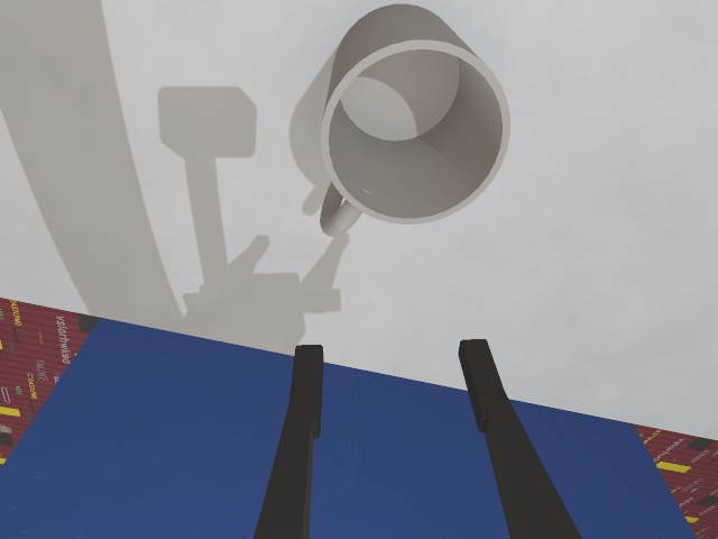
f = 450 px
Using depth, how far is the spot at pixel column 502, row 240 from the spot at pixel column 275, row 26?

Approx. 195 mm

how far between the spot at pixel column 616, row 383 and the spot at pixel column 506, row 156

Approx. 260 mm

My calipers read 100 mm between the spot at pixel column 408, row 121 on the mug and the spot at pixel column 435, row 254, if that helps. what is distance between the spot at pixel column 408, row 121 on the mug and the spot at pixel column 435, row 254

100 mm

